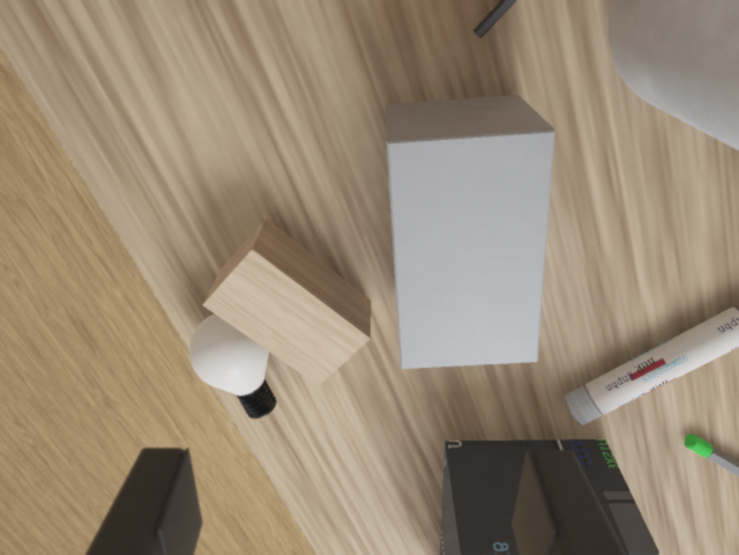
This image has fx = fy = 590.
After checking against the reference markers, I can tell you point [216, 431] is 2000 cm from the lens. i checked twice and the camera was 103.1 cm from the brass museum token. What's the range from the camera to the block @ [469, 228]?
I'd estimate 21 cm.
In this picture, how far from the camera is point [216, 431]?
About 148.7 cm, going by the photo. Is 2000 cm a typo?
